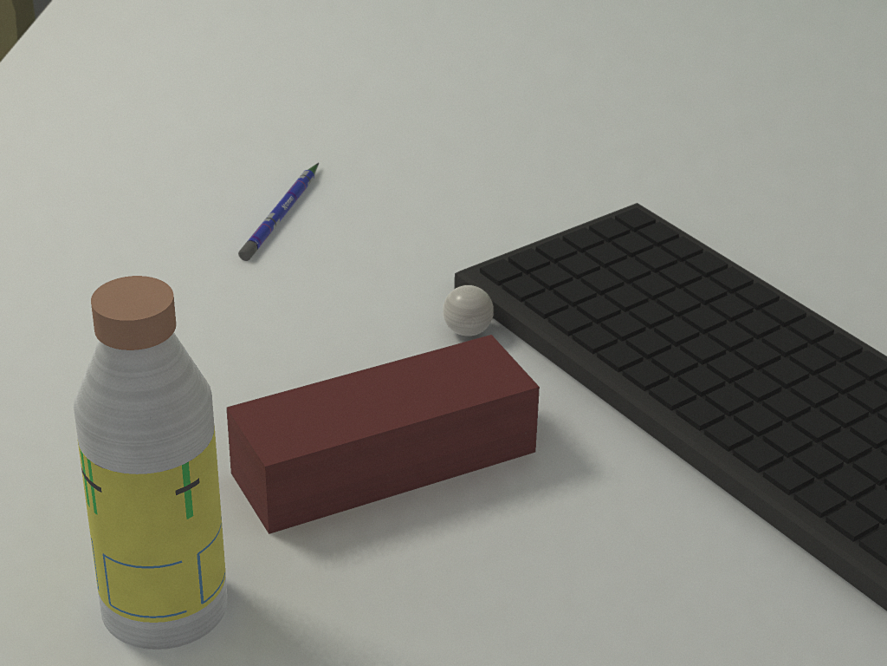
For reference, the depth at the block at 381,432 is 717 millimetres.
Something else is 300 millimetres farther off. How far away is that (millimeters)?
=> 1017 millimetres
